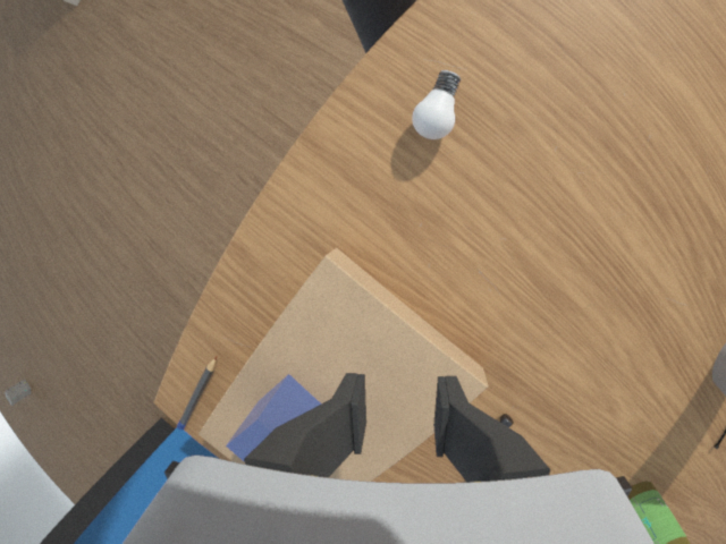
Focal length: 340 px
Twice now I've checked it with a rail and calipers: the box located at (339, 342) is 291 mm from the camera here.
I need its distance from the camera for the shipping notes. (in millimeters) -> 291 mm.
